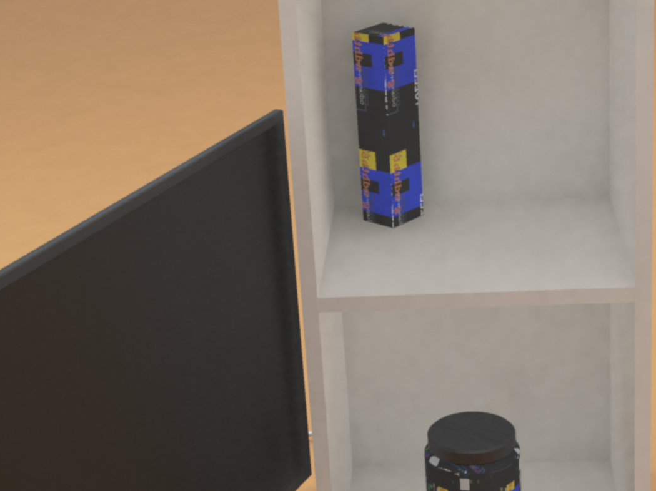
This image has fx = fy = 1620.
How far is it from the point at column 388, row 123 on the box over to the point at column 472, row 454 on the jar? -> around 0.31 meters
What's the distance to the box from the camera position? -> around 1.48 meters
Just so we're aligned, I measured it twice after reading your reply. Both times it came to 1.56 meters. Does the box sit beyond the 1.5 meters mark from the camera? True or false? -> true
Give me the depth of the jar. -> around 1.52 meters
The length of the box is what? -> around 0.2 meters
